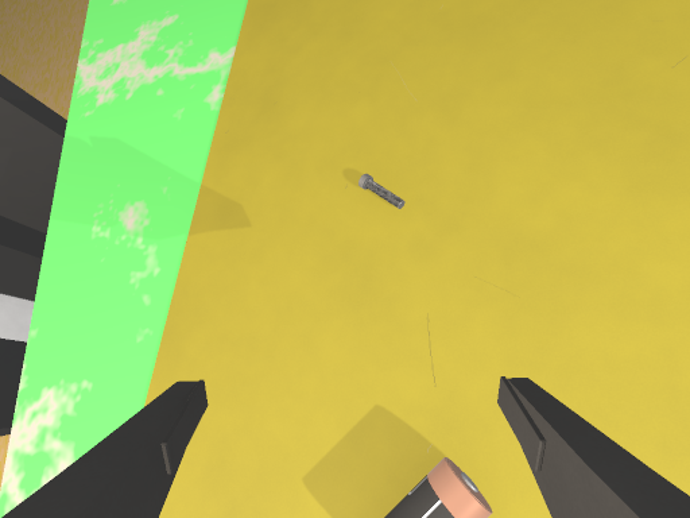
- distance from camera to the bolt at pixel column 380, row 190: 23.2cm
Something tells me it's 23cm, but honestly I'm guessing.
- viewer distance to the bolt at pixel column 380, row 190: 23.2cm
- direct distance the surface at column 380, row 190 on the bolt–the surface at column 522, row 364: 12.1cm
